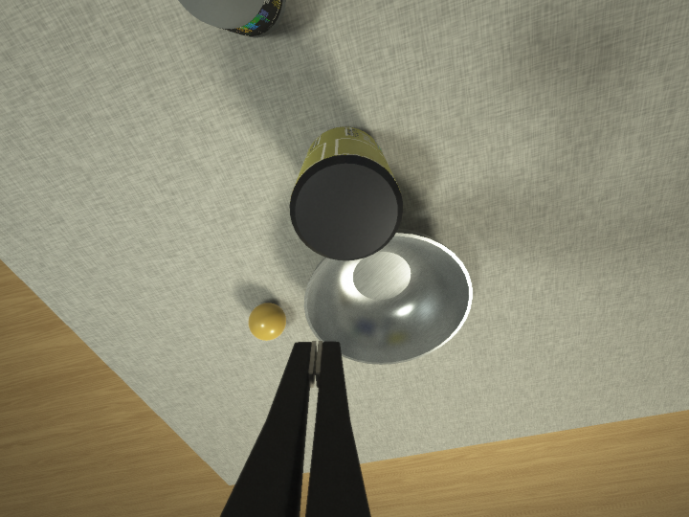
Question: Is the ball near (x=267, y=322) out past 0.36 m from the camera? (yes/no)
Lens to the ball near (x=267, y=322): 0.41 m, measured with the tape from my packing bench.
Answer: Yes

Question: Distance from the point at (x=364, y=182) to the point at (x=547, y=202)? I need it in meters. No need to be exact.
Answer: Straight line: 0.27 m.

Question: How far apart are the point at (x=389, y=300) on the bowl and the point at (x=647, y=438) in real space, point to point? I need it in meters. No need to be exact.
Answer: It comes to 2.73 m.

